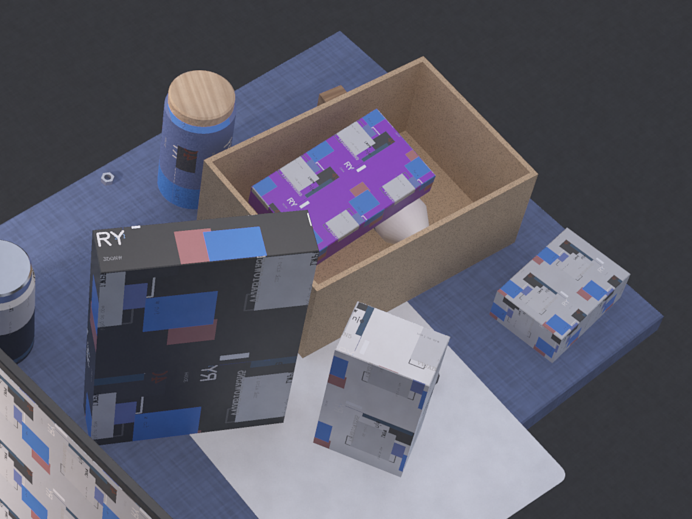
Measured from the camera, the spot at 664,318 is 9.5 ft away.
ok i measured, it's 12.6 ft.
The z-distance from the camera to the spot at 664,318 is 12.6 ft.
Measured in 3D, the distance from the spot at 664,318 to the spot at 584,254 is 3.8 ft.
